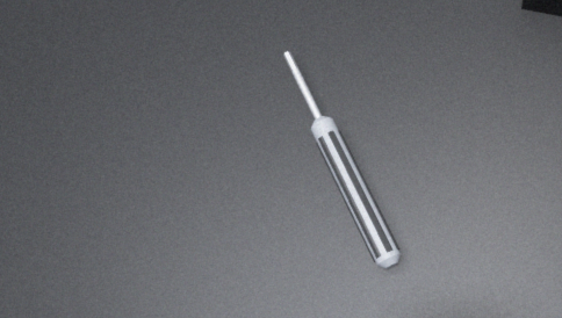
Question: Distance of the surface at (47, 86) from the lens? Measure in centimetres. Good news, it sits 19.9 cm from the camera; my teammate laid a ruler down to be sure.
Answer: 19.9 centimeters

